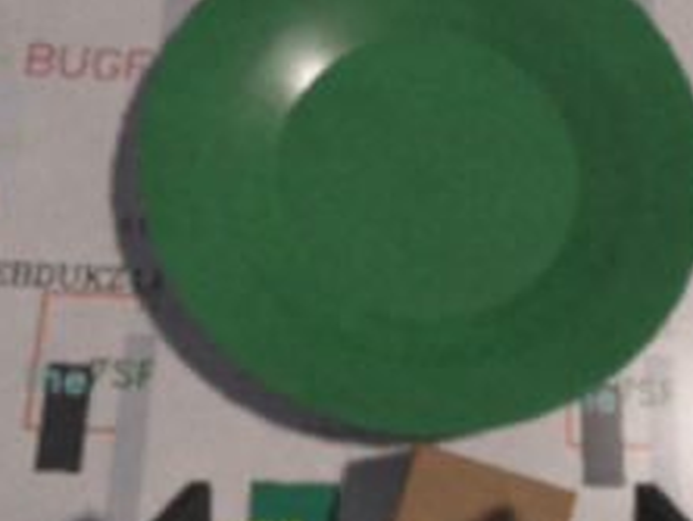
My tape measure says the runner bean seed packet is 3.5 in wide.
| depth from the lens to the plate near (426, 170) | 9.2 in. |
